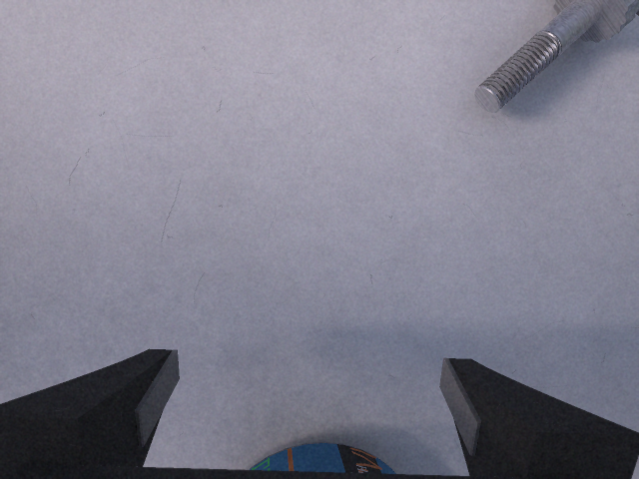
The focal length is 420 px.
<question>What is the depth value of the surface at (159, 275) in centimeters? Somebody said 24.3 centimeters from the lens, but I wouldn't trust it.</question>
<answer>15.6 centimetres</answer>
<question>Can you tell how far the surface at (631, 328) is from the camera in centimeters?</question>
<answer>18.1 centimetres</answer>
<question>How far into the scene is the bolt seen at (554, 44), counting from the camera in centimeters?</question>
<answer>14.9 centimetres</answer>
